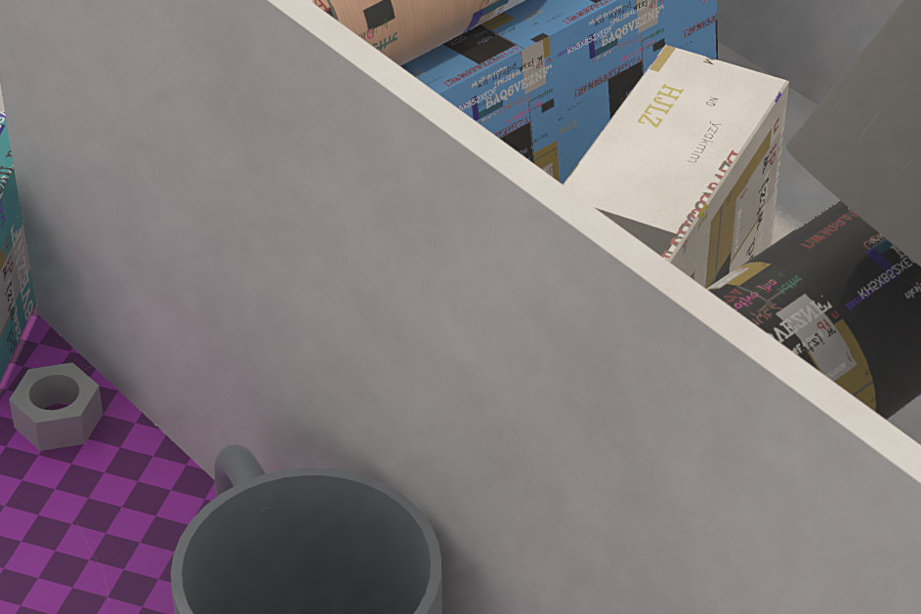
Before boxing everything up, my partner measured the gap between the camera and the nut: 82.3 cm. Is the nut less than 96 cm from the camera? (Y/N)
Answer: Y
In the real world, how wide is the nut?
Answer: 2.9 cm
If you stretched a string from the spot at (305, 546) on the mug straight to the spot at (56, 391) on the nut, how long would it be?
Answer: 14.5 cm
